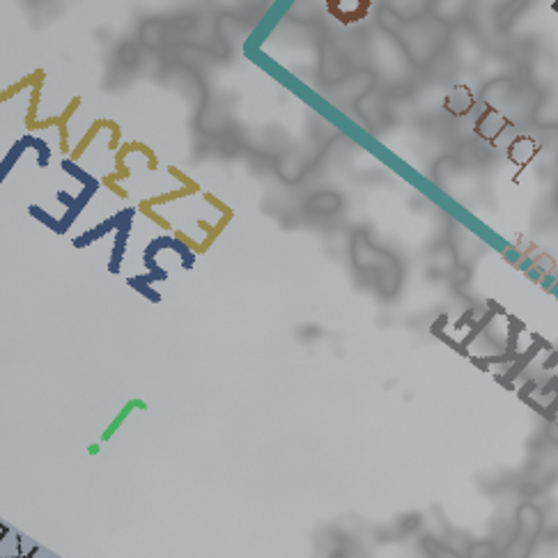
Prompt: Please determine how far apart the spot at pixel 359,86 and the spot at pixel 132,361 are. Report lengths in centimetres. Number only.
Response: 8.6

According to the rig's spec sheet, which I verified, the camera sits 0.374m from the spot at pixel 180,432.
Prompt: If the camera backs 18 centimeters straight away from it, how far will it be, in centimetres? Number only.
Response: 55.4

